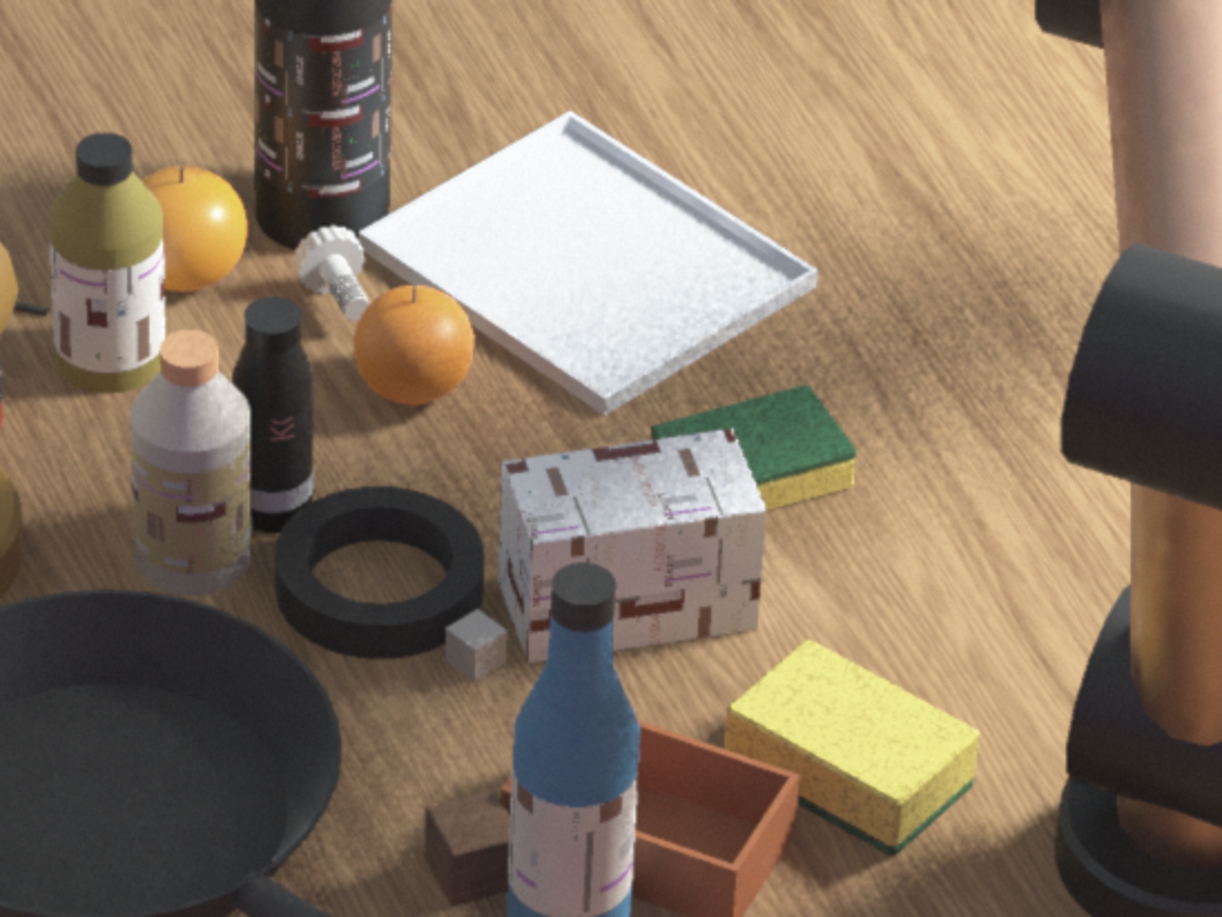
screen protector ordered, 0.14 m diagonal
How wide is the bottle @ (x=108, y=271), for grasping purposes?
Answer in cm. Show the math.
Depth: about 314.3 cm
Edge pixels: (52, 263), (162, 260)
Span in pixels = sqrt((162 - 52)^2 + (263 - 260)^2) = 110 px
Focal length: about 5860 px
True span = depth * span in pixels / focal length = 314.3 * 110 / 5860 = 5.9 cm
